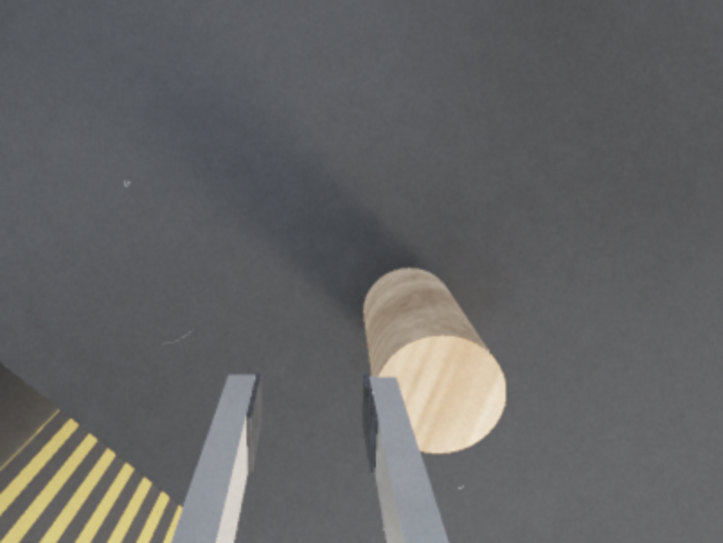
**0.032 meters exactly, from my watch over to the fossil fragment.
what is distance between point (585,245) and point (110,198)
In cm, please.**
Around 15.6 centimeters, point to point.

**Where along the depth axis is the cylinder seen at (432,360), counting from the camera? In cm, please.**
12.6 centimeters or so.

